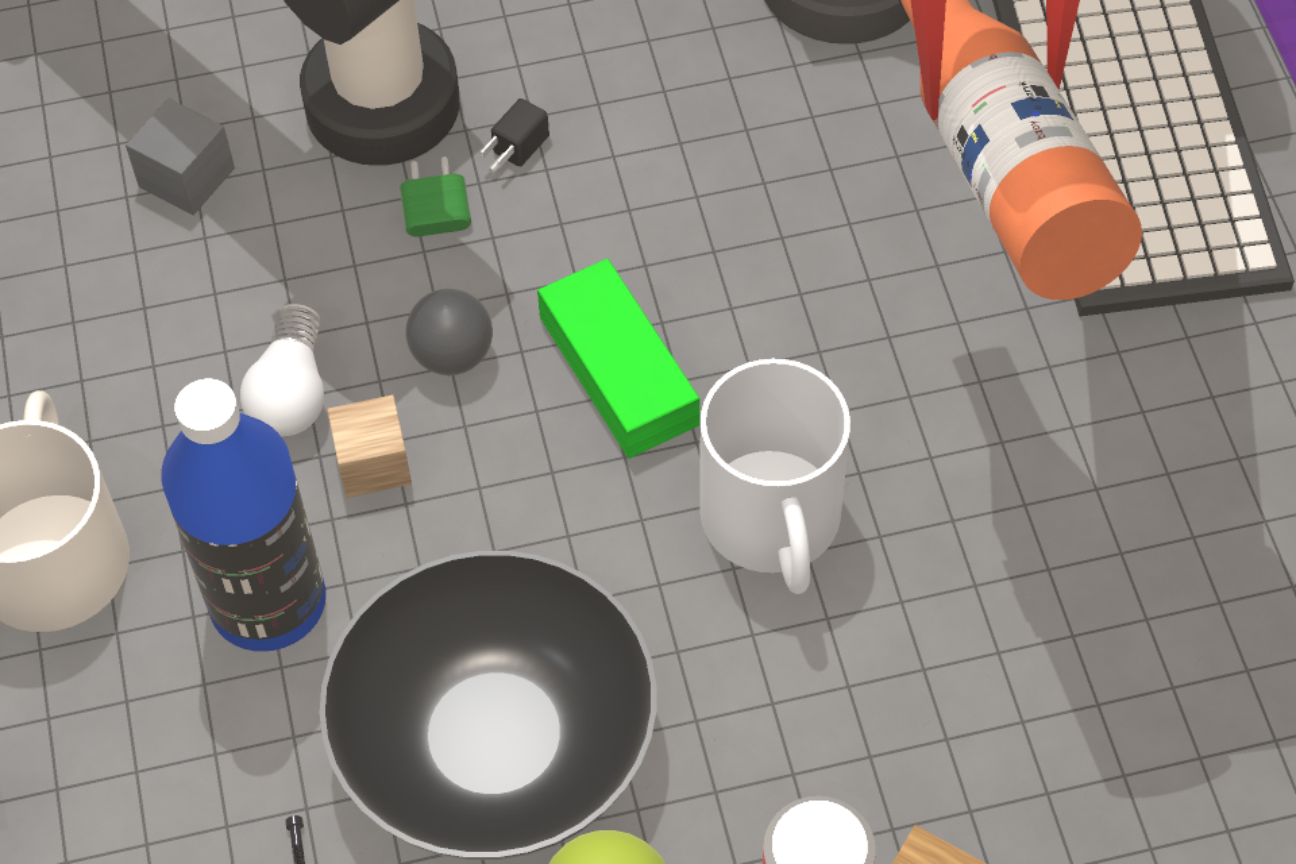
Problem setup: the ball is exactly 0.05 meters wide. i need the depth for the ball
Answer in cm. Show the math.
Physical span = 5.0 cm, as given
Edges: (405, 332), (492, 332)
Span in the image = 492 − 405 = 87 px
Focal length ≈ 2470 px
Depth = focal length × physical span / span in the image = 2470 × 5.0 / 87 = 142.0 cm
